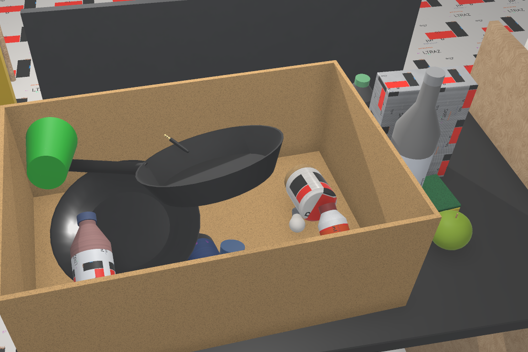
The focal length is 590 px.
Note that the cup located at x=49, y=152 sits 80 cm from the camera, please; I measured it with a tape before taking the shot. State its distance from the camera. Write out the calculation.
Depth = 80.0 cm (from the question)
No estimate is needed, so the answer is 80.0 cm.
